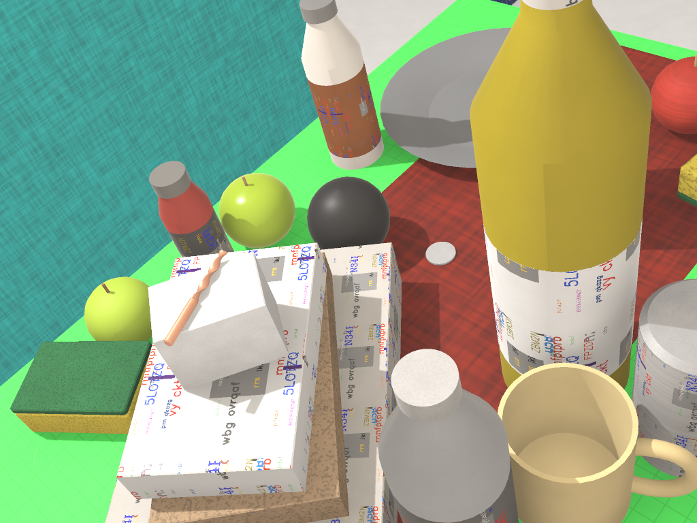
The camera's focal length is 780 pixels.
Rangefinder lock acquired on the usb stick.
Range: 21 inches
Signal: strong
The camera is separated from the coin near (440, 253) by 26 inches.
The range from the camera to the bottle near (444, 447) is 14 inches.
